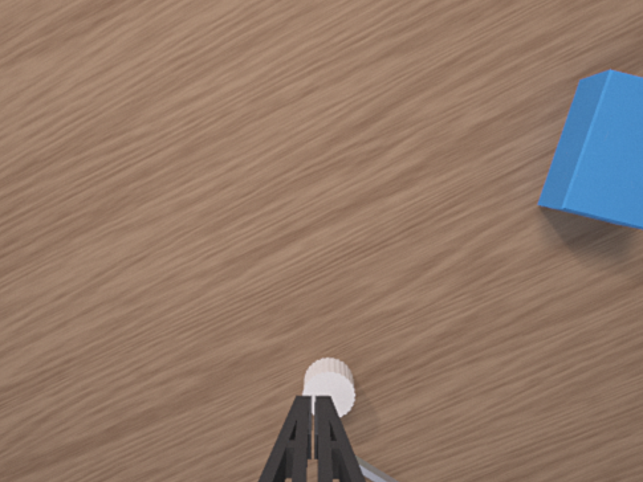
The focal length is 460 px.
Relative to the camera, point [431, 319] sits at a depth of 24.7 cm.
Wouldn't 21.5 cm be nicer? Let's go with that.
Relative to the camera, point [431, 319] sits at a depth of 24.7 cm.
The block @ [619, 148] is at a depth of 20.7 cm.
